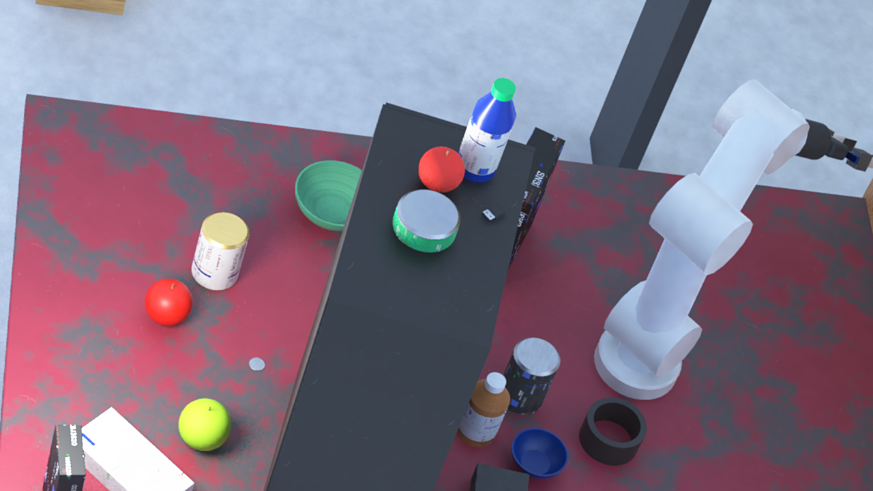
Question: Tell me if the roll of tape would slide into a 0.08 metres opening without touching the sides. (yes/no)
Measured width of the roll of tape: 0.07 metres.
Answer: yes

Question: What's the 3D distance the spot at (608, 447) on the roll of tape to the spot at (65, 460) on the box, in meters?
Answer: Straight line: 0.64 metres.

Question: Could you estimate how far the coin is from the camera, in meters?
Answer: 2.93 metres from the camera.

